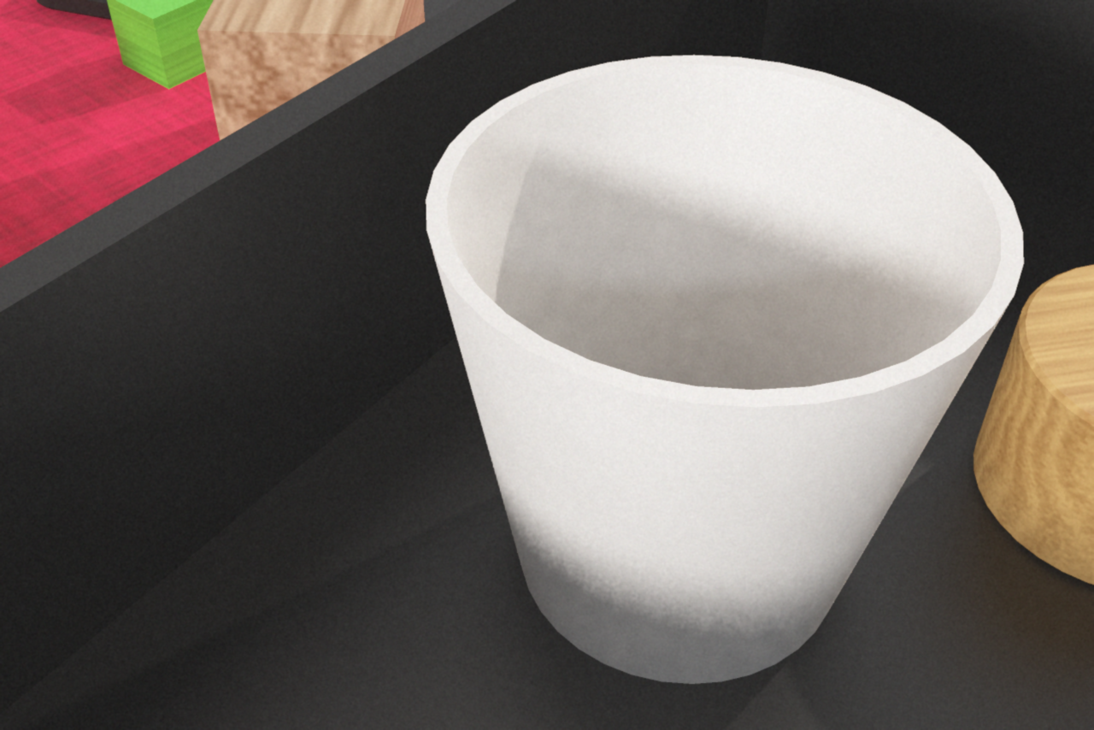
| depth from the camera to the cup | 23.3 centimeters |
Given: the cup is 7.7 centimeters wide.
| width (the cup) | 7.7 centimeters |
